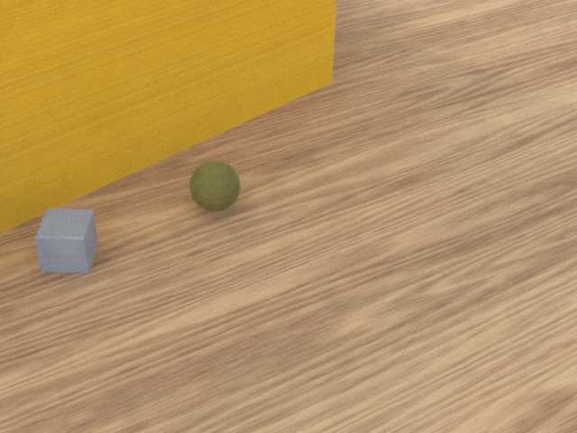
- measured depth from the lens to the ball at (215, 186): 64 cm
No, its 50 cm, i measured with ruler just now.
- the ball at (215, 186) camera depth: 50 cm
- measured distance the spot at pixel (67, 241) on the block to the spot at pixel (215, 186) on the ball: 9 cm
